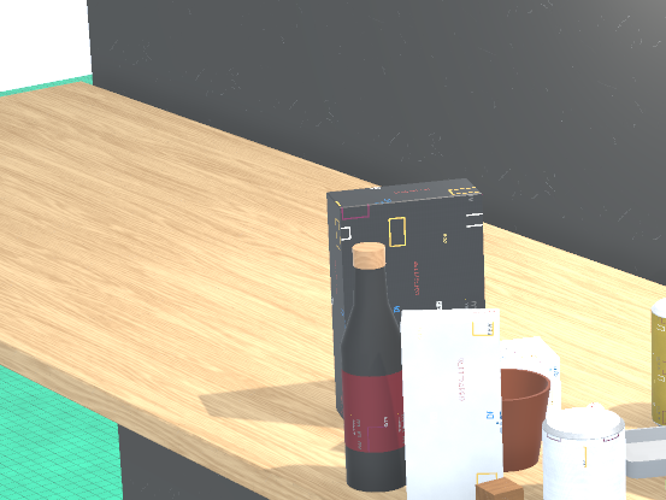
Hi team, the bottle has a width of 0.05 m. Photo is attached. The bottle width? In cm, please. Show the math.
True span = 5.0 cm (given)
So the width is 5.0 cm.
